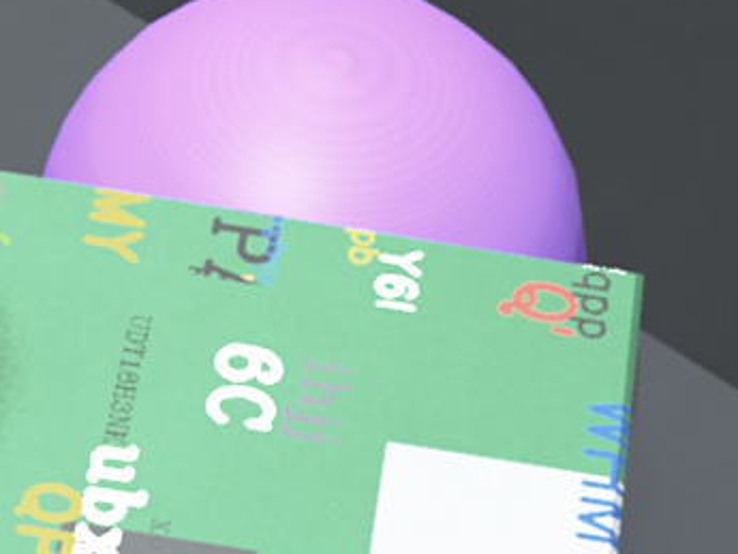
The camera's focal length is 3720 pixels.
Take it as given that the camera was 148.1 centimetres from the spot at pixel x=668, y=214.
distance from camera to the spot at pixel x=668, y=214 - 148.1 centimetres
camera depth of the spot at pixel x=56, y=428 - 32 centimetres
